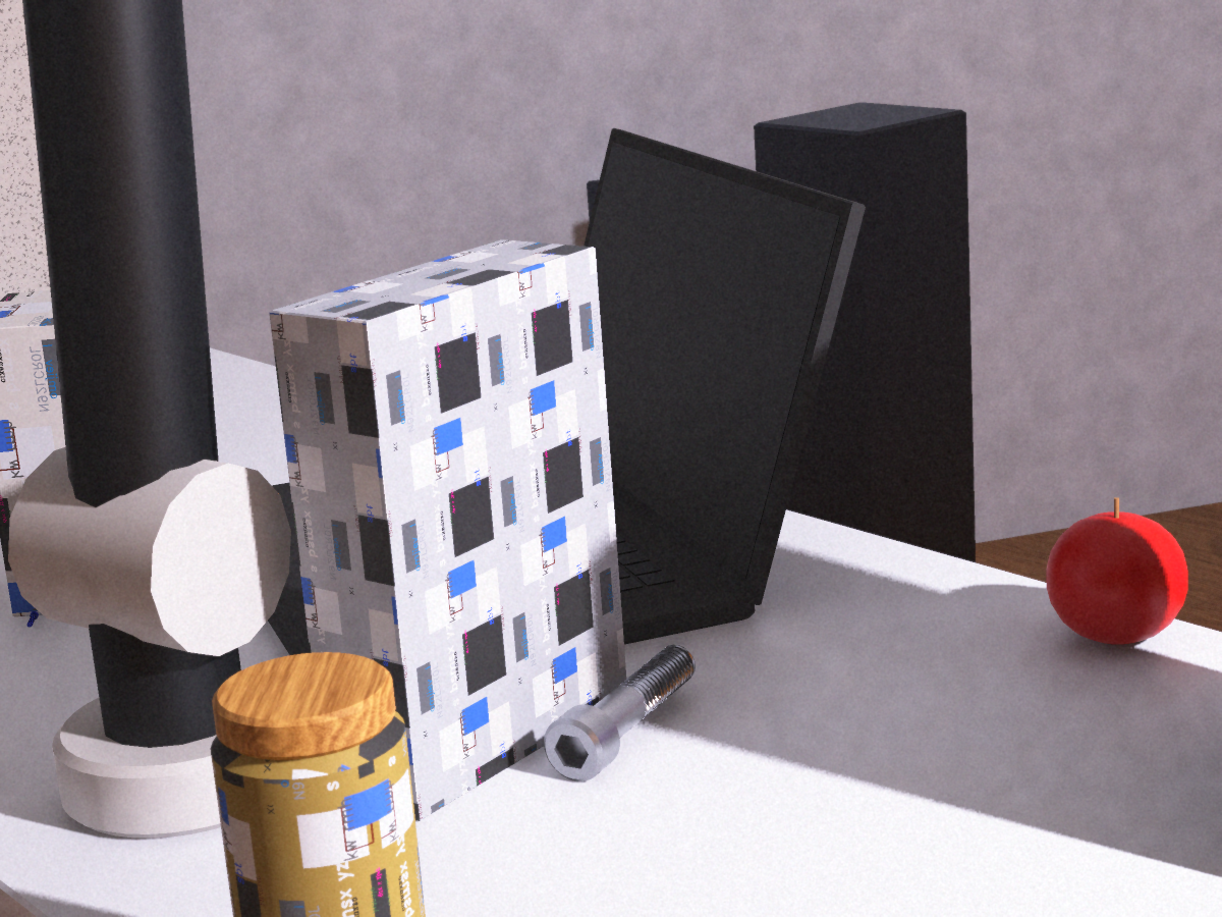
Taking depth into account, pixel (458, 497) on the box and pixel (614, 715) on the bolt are 13.1 cm apart.
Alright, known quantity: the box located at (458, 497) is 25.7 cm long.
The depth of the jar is 78.2 cm.
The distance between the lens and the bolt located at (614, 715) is 106.3 cm.
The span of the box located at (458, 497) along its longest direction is 25.7 cm.
